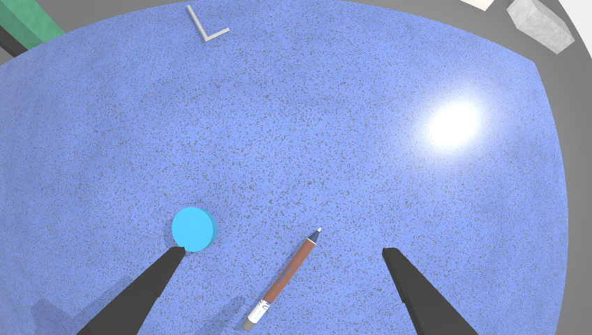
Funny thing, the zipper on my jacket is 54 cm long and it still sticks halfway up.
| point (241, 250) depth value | 17.6 cm. |
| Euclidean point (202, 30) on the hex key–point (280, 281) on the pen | 24.5 cm. |
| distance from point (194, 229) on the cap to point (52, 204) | 19 cm. |
